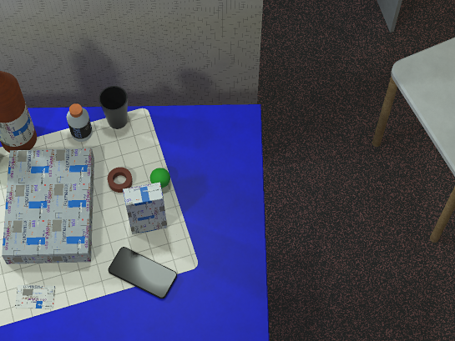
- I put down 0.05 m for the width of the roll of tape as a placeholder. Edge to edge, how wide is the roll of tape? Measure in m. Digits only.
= 0.06
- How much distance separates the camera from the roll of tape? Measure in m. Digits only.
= 2.31
